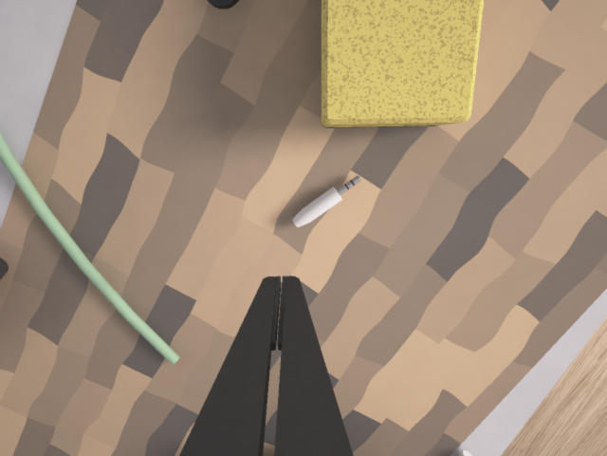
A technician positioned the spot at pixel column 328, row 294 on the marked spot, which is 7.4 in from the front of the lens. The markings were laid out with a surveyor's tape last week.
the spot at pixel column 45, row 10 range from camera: 6.1 in
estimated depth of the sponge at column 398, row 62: 4.9 in
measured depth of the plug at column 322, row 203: 6.5 in
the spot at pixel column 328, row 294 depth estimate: 7.4 in
